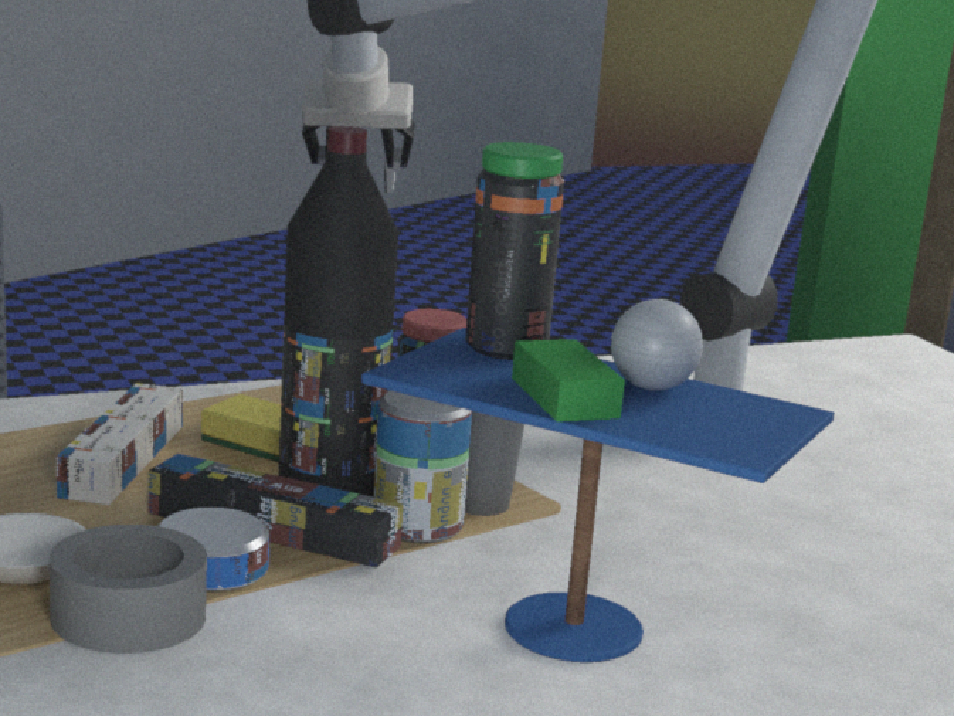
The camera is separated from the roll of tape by 113.6 cm.
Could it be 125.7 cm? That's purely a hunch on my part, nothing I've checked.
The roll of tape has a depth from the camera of 113.6 cm.
